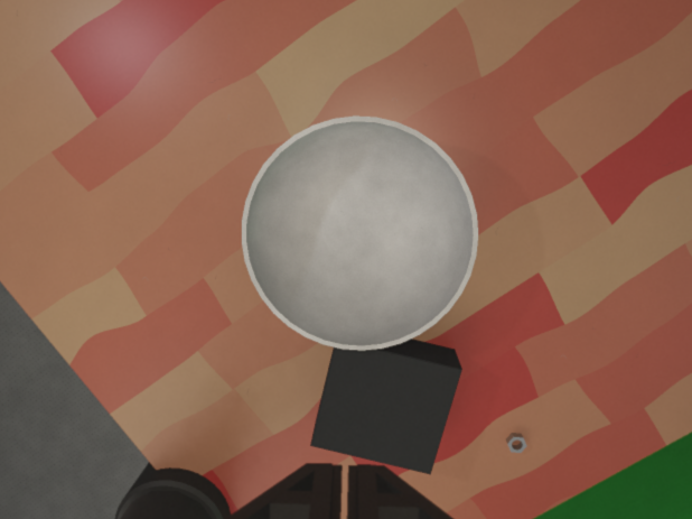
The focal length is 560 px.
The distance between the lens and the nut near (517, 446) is 17 in.
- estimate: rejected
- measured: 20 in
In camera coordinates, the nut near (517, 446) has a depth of 20 in.
